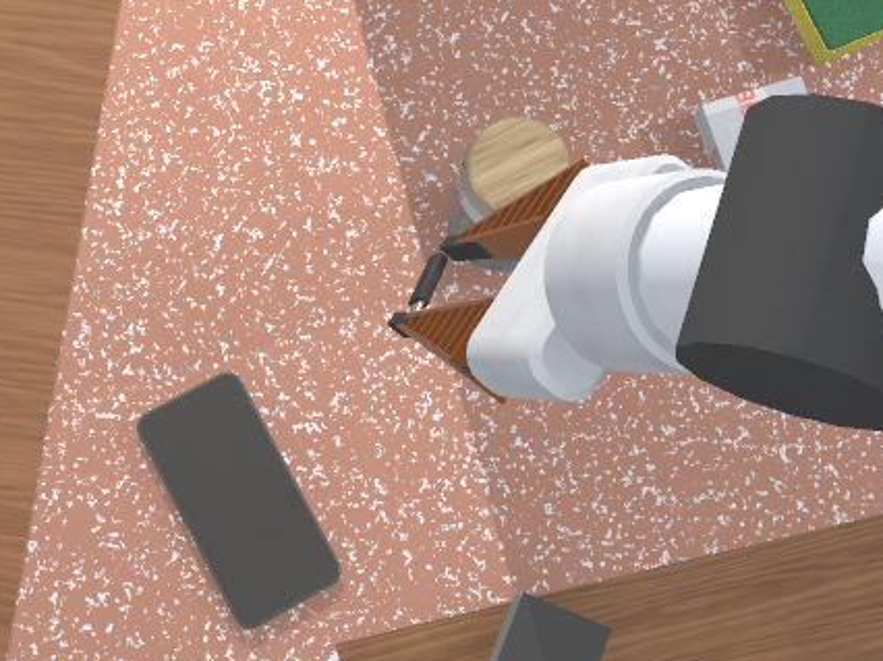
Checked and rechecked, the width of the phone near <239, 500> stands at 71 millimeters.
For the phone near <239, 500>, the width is 71 millimeters.
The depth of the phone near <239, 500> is 1170 millimeters.
